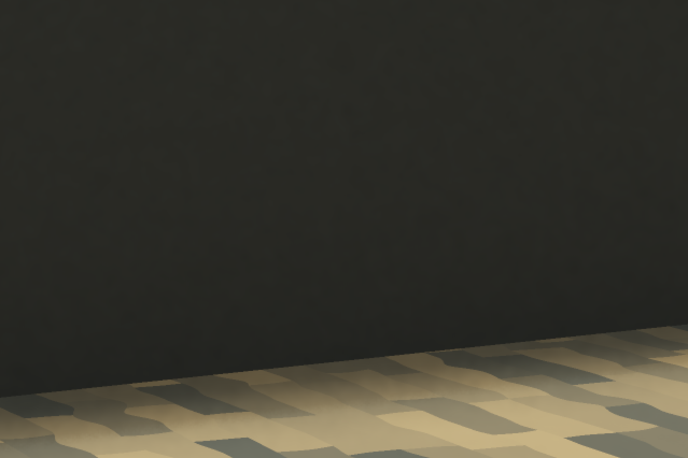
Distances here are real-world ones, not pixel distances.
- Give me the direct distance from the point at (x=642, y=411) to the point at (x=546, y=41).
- 16.6cm.
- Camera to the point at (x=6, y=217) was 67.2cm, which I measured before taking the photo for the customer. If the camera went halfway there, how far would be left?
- 33.6cm.
